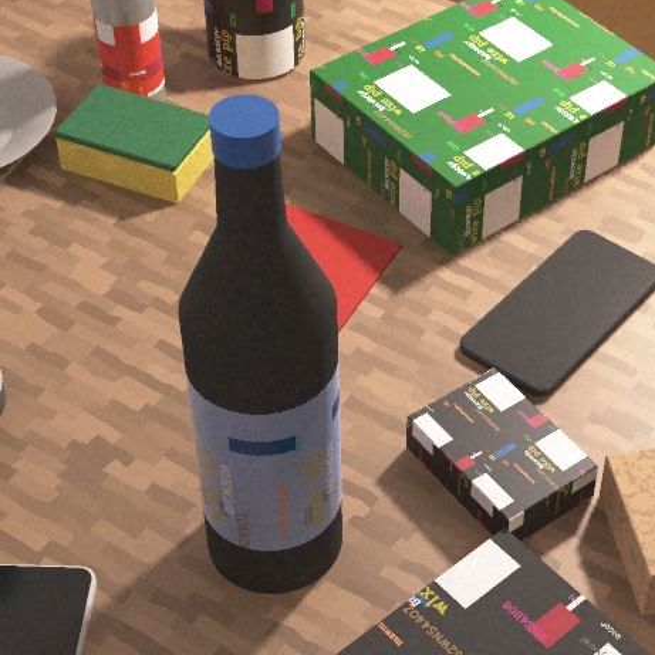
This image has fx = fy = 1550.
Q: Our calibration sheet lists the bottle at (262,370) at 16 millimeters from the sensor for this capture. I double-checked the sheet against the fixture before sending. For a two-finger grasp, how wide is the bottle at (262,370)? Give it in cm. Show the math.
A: 16 millimeters can't be right, so I'll go by the picture.
Distance ≈ 73.9 cm
Edges: (184, 353), (336, 334)
Size in pixels = √((336 - 184)² + (353 - 334)²) = 153 px
Actual size = distance × size in pixels / focal length = 73.9 × 153 / 1550 = 7.3 cm
